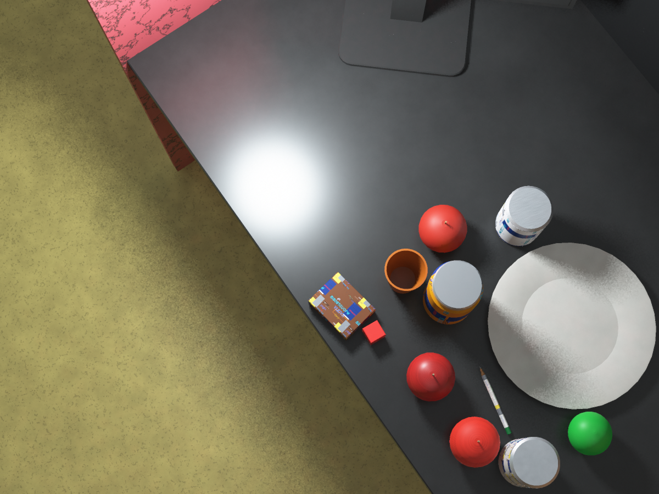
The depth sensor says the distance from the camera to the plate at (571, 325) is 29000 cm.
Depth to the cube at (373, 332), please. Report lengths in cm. Around 157 cm.
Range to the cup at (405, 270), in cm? Maybe 162 cm.
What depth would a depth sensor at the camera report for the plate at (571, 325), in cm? 29000 cm can't be right. It looks like about 160 cm.
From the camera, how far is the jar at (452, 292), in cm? It's about 147 cm away.
